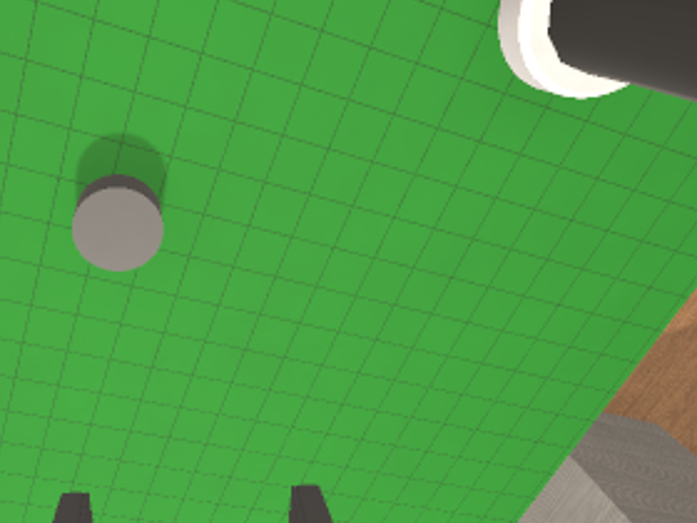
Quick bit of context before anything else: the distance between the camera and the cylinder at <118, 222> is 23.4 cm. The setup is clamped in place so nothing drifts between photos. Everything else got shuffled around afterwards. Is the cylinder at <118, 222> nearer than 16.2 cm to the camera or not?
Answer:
Nope.
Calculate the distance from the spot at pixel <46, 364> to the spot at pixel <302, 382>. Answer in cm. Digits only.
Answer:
14.4
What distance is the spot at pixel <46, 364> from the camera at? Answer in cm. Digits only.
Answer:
27.1
